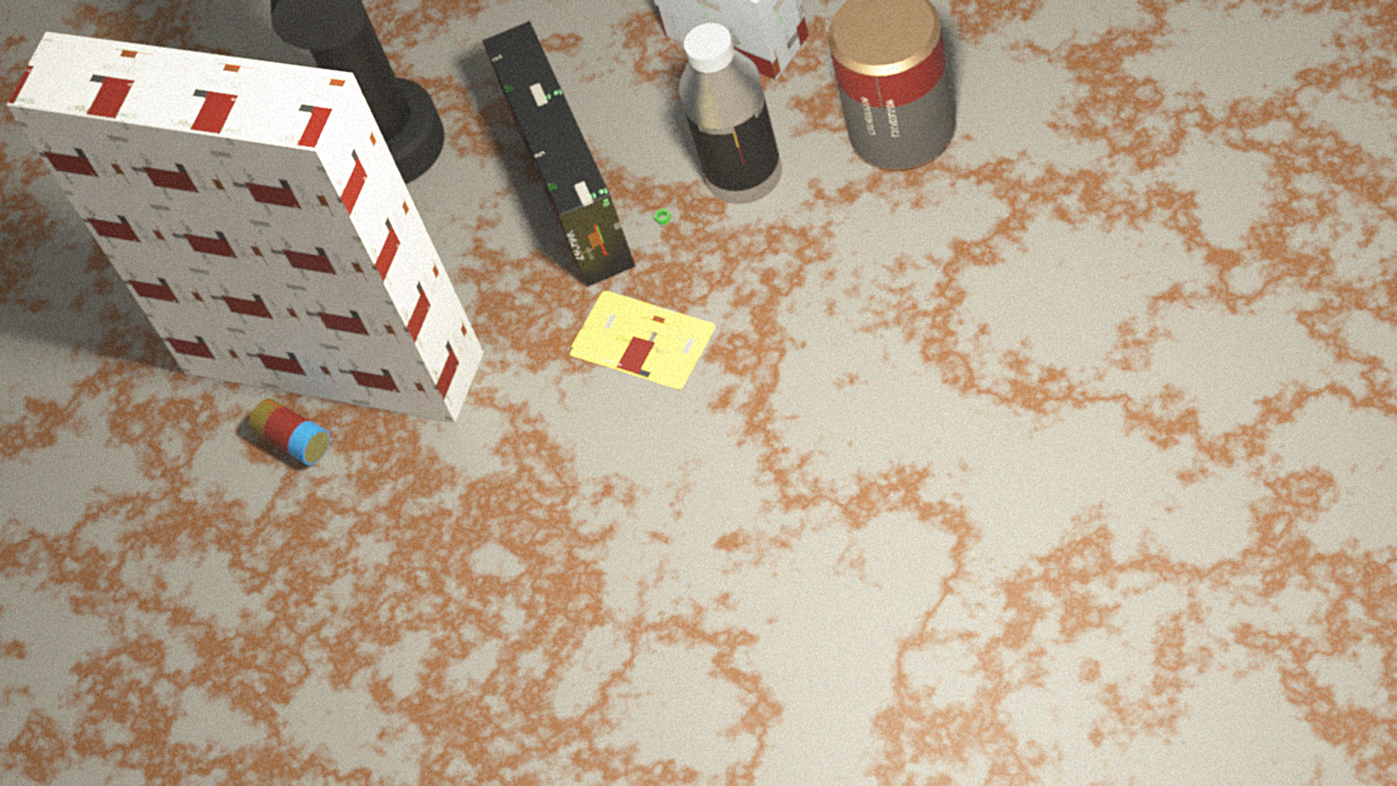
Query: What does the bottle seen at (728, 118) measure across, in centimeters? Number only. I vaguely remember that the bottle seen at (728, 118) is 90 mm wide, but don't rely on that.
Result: 5
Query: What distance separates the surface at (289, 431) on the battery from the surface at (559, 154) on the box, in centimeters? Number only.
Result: 26
